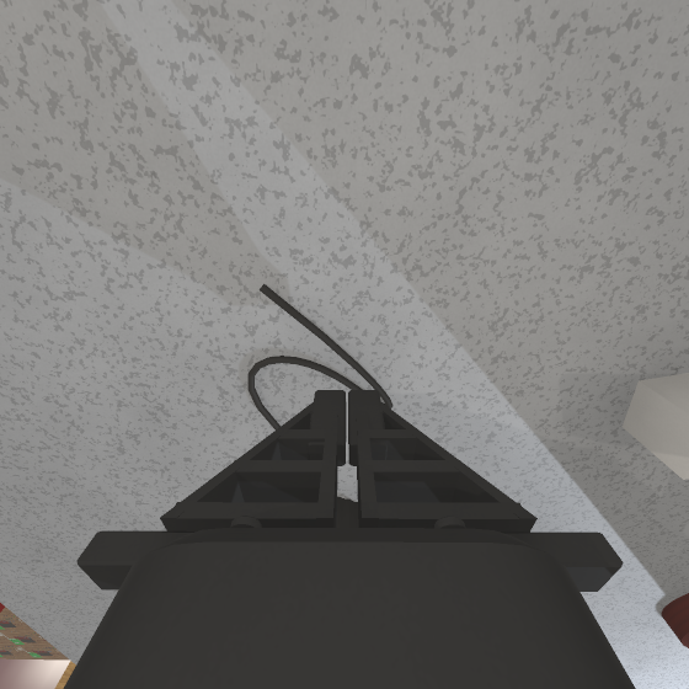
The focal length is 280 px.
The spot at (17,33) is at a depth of 7 cm.
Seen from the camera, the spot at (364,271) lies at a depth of 10 cm.
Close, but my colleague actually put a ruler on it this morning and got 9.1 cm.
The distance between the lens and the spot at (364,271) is 9.1 cm.
